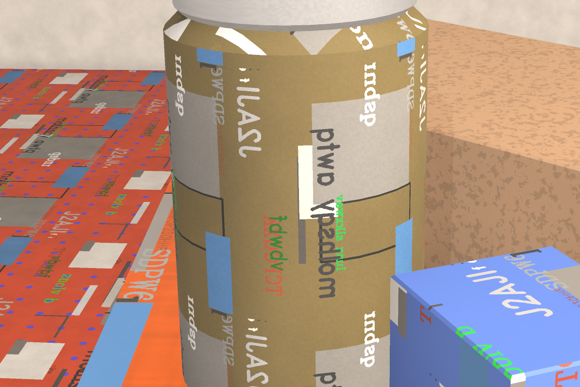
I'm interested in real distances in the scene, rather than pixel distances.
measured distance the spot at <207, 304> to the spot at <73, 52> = 124 inches
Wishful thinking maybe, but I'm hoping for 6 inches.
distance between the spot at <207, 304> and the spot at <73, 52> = 124 inches
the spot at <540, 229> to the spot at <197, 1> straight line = 6 inches
